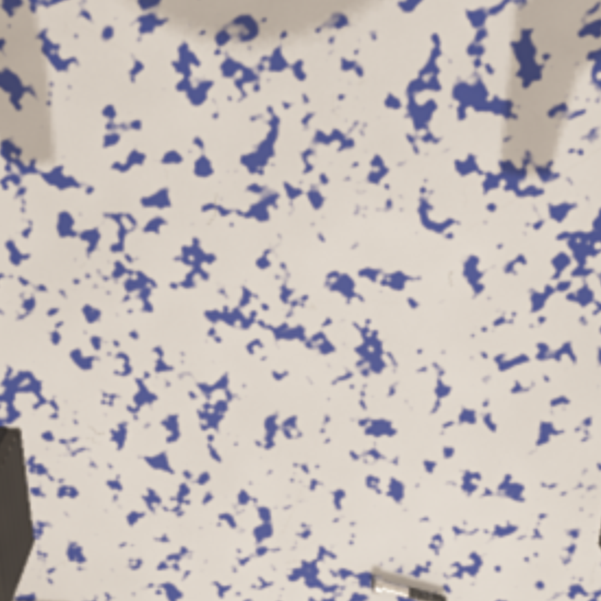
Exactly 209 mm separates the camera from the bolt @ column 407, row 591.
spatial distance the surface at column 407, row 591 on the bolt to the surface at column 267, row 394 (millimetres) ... 68
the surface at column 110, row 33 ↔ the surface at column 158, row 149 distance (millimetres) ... 28
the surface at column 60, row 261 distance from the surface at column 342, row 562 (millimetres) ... 112
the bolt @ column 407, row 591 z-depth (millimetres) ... 209
